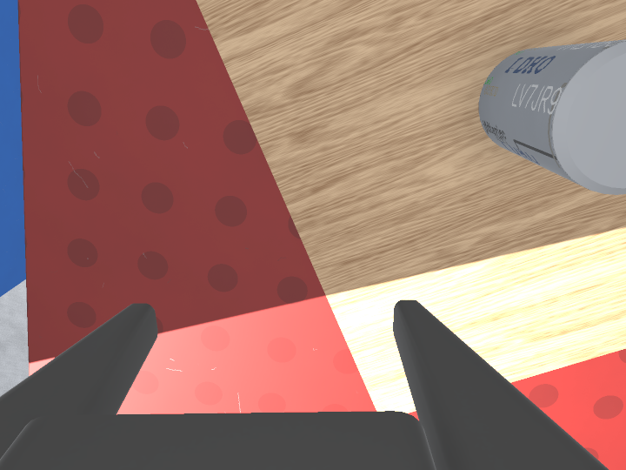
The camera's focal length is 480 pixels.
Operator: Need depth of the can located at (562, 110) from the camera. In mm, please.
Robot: 204 mm
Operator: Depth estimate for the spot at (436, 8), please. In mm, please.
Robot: 302 mm
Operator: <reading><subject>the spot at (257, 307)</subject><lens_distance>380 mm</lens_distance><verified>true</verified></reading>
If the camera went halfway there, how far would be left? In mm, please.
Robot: 190 mm
